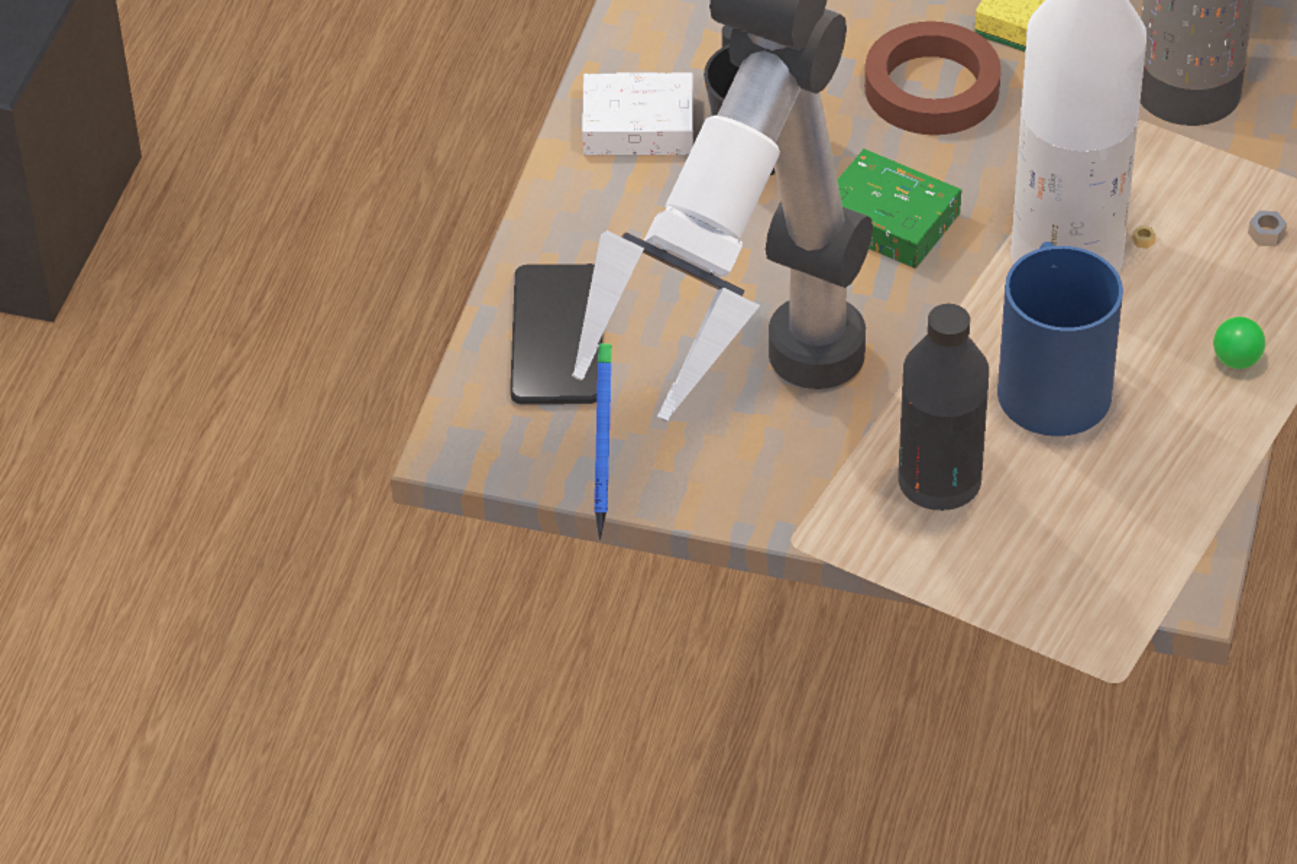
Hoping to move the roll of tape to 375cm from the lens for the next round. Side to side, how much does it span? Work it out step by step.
Depth ≈ 301.1 cm
Edges: (864, 78), (999, 78)
Size in pixels = 999 − 864 = 135 px
Focal length ≈ 3730 px
True size = depth × size in pixels / focal length = 301.1 × 135 / 3730 = 10.9 cm
